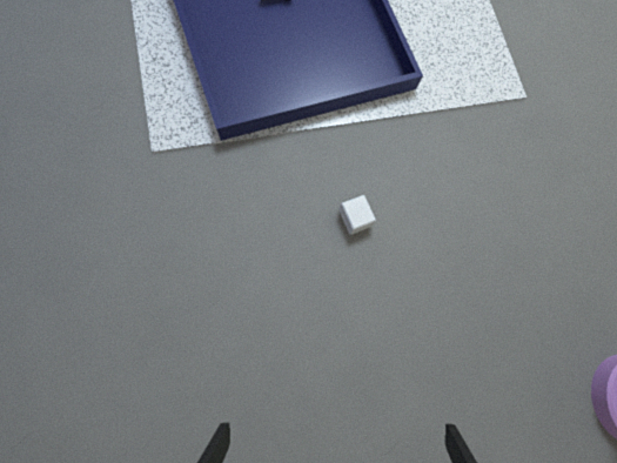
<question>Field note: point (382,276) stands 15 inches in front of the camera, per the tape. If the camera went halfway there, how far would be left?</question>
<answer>7.5 inches</answer>
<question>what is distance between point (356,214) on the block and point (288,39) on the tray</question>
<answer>9.2 inches</answer>
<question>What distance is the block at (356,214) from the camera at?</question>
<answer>14.7 inches</answer>
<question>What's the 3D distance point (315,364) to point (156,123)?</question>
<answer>12 inches</answer>
